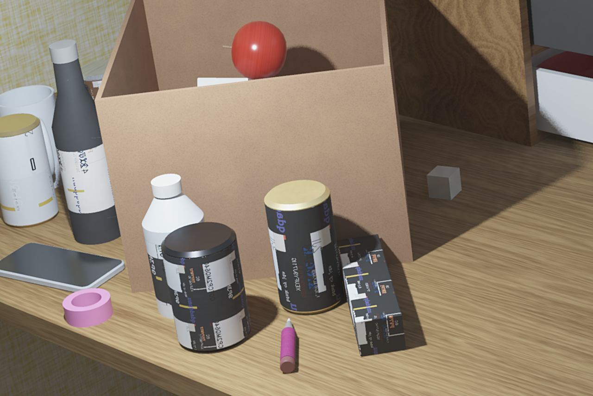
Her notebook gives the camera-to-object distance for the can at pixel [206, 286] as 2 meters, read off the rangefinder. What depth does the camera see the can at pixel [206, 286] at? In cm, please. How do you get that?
Distance from the camera ≈ 200.0 cm (given)
So the depth is 200.0 cm.
